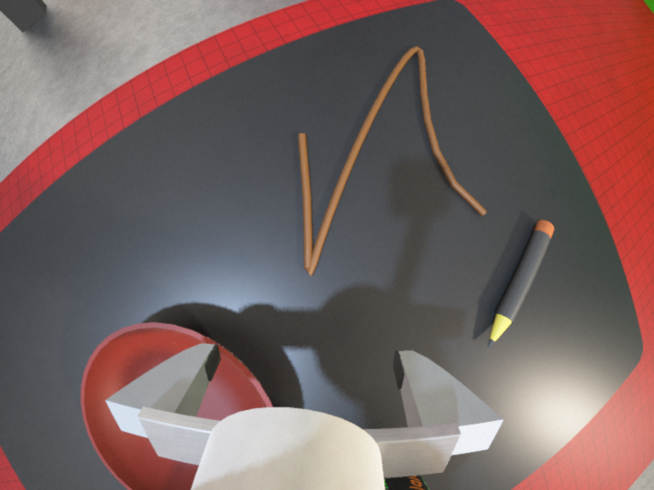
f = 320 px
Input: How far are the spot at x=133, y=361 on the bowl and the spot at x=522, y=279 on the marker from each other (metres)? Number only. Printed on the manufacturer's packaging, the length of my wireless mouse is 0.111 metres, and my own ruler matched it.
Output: 0.275
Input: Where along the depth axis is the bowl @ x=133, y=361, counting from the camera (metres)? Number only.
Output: 0.183
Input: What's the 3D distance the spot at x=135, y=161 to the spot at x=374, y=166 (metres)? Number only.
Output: 0.179
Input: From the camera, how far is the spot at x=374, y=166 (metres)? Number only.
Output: 0.219
